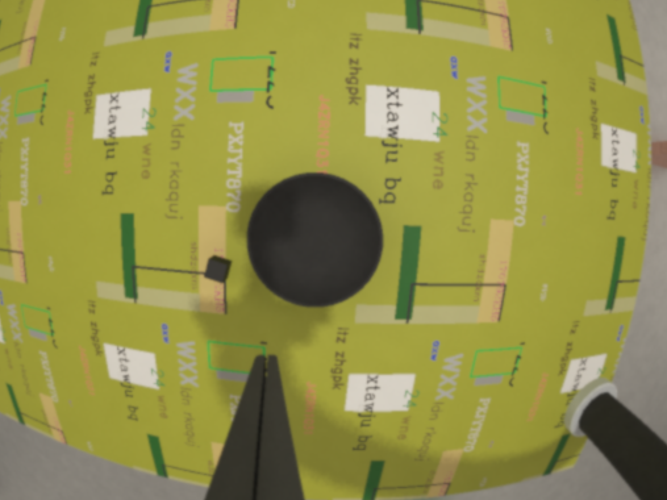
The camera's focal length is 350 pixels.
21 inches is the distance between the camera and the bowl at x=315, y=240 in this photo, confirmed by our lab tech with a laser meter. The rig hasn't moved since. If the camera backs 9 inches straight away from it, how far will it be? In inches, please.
30

